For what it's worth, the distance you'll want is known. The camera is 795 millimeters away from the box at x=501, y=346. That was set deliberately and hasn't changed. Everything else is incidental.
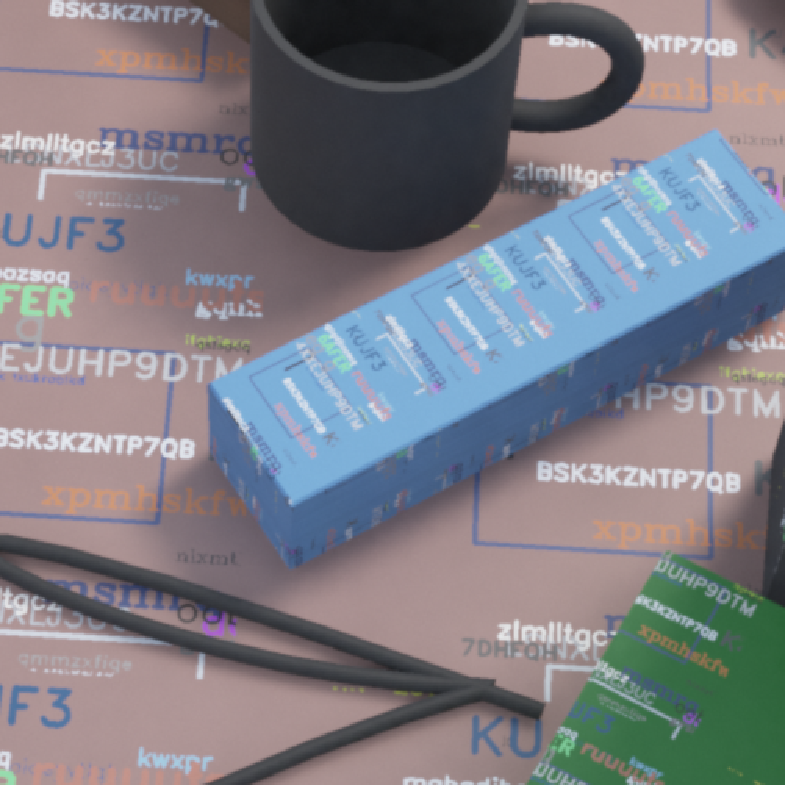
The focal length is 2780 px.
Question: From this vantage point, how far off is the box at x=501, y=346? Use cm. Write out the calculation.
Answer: Depth ≈ 79.5 cm, as given
So the depth is 79.5 cm.
